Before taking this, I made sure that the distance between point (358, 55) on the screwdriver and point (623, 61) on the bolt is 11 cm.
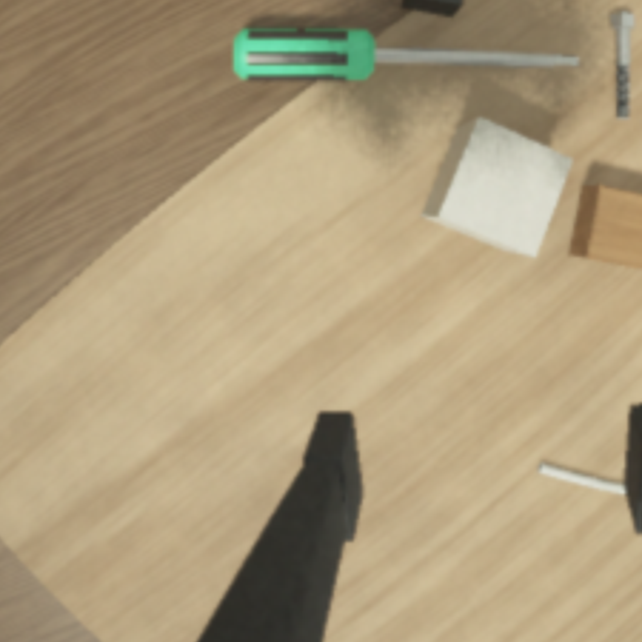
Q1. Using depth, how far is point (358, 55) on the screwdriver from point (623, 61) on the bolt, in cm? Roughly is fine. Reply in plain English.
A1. 11 cm

